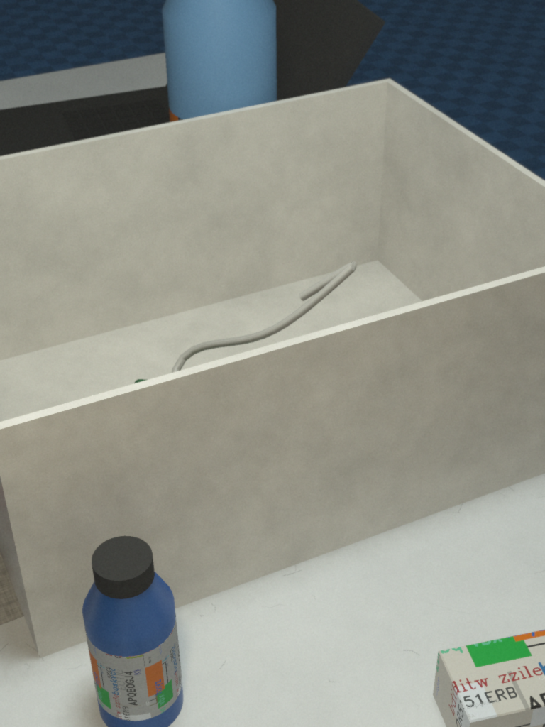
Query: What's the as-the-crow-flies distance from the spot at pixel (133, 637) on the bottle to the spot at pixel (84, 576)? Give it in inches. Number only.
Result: 3.1
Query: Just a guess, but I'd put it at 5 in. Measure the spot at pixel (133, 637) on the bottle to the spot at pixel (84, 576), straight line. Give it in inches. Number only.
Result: 3.1
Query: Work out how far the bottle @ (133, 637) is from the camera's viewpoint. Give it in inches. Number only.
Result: 20.9
